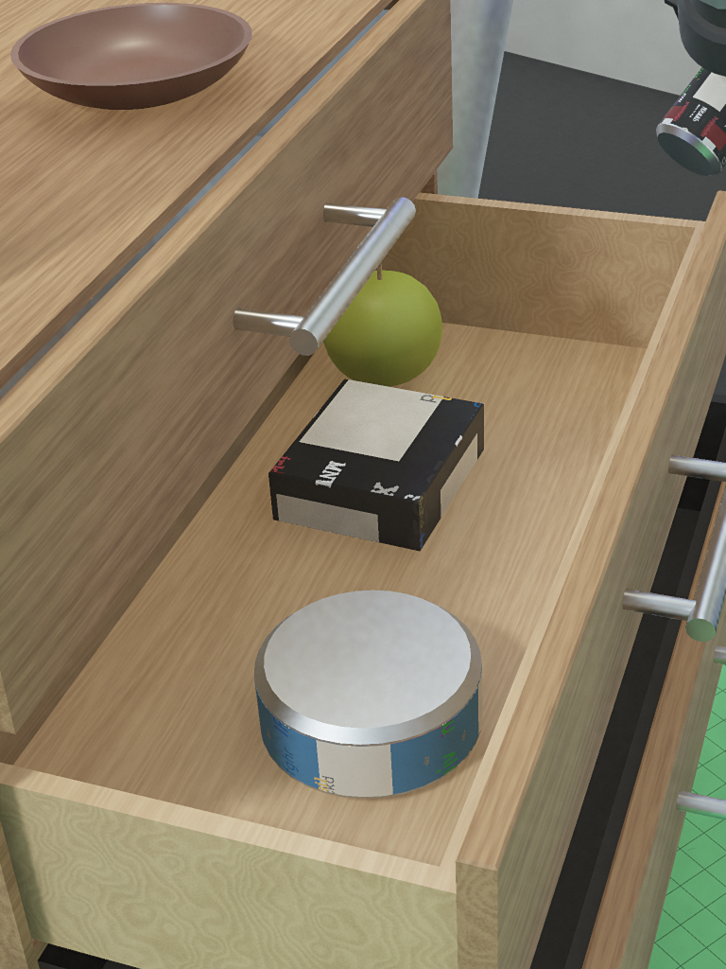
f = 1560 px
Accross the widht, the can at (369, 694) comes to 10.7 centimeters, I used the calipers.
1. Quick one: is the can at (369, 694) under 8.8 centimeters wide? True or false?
False.
